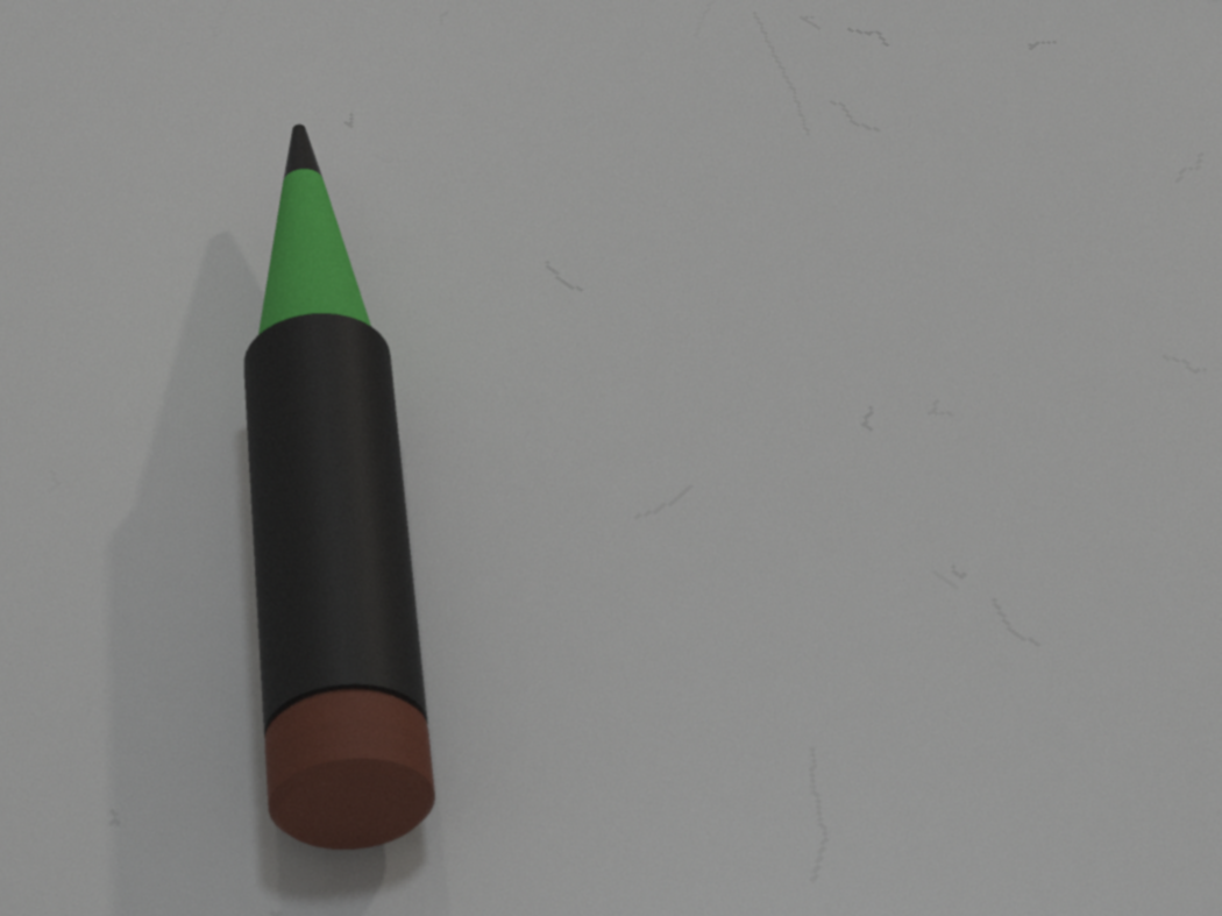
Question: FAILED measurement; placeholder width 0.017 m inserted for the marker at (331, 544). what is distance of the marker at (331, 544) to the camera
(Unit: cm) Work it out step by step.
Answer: Physical span ≈ 1.7 cm
Edge pixels: (250, 491), (403, 482)
Span in the image = √((403 - 250)² + (491 - 482)²) = 153 px
Focal length ≈ 2680 px
Distance from the camera = focal length · physical span / span in the image = 2680 · 1.7 / 153 = 29.8 cm
